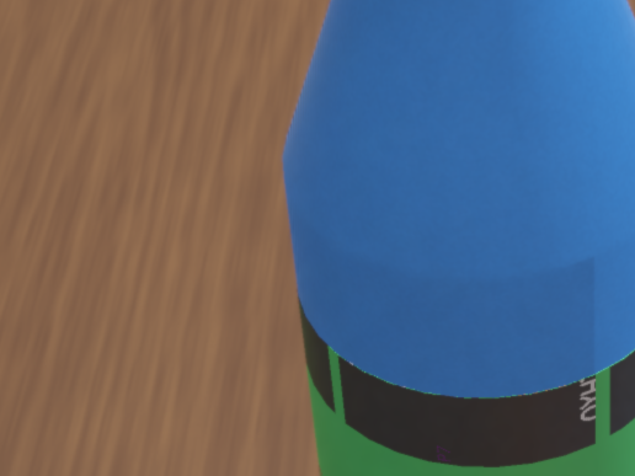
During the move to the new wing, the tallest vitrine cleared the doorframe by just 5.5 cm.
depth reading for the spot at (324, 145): 29 cm
